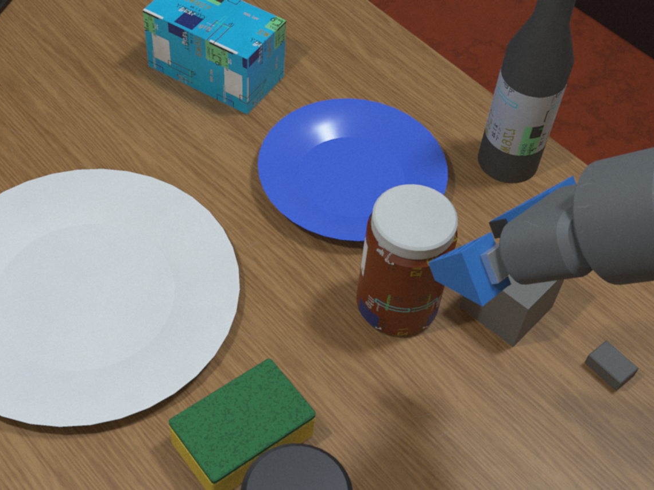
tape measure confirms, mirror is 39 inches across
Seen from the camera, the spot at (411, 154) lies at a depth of 38.1 inches.
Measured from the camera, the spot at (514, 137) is 36.1 inches away.
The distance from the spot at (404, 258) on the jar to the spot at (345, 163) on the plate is 8.7 inches.
